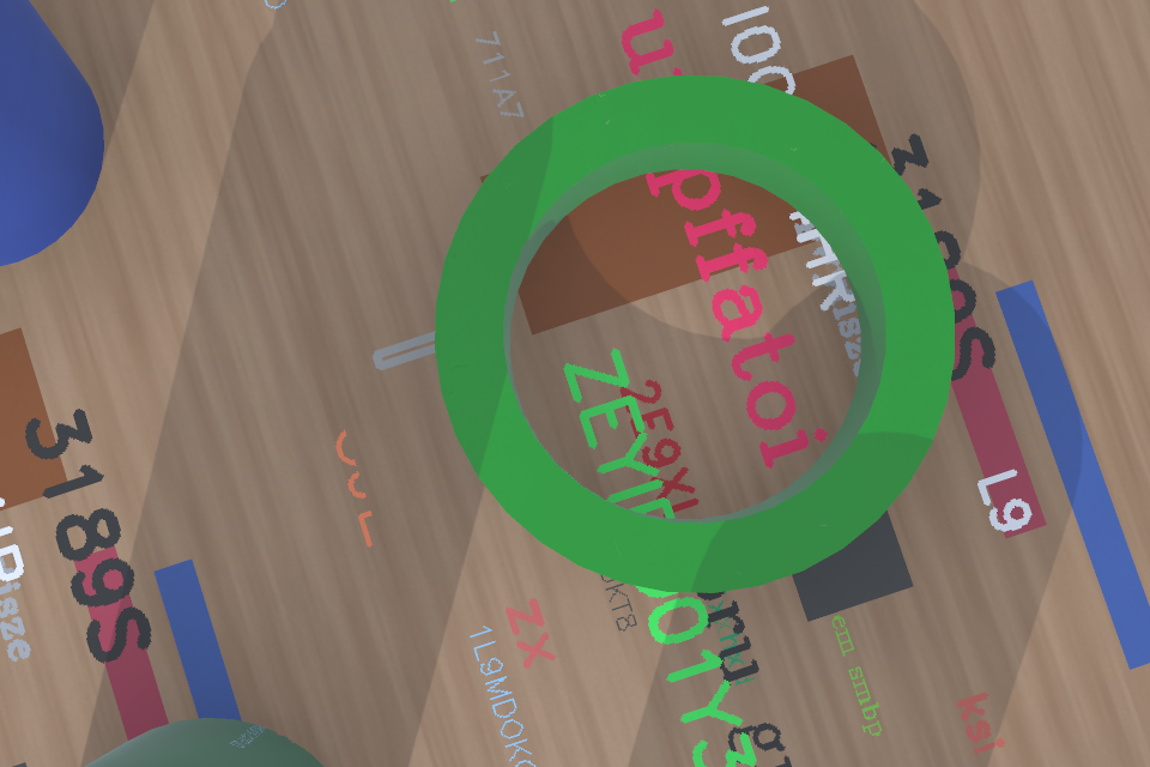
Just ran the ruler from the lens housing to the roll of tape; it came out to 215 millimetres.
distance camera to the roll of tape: 215 millimetres.
